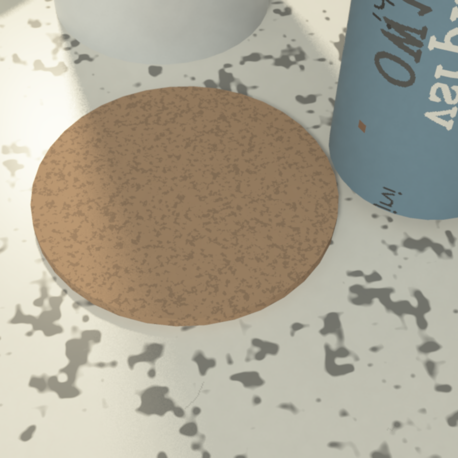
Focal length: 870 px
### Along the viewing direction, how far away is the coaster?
28 cm

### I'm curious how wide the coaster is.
9.9 cm

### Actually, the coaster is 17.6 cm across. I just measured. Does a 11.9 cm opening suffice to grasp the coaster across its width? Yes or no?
No

